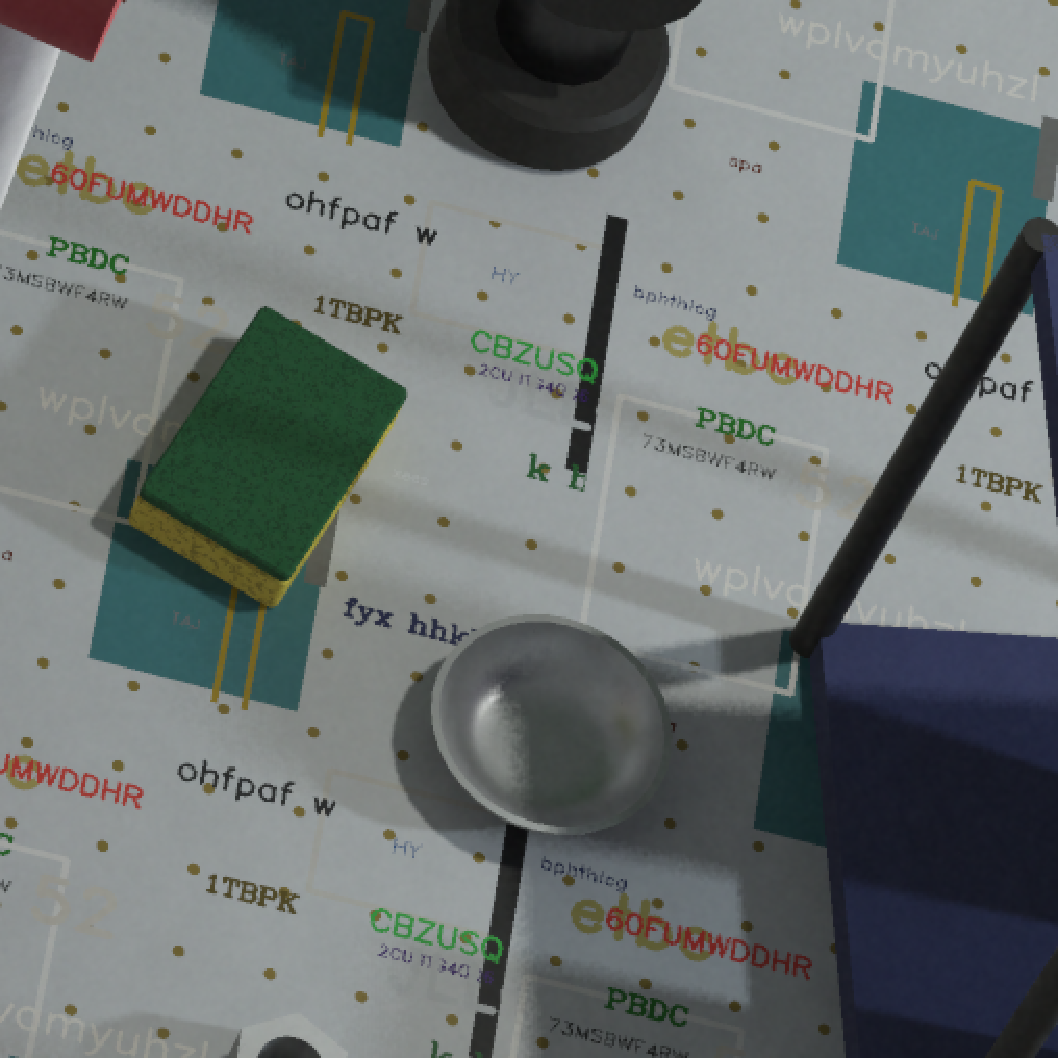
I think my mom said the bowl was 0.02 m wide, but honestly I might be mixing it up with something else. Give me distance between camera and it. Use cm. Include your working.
True span ≈ 8.6 cm
Endpoints: (434, 724), (669, 724)
Span in pixels = 669 - 434 = 235 px
Focal length ≈ 9190 px
Distance from the camera = focal length · true span / span in pixels = 9190 · 8.6 / 235 = 336.3 cm
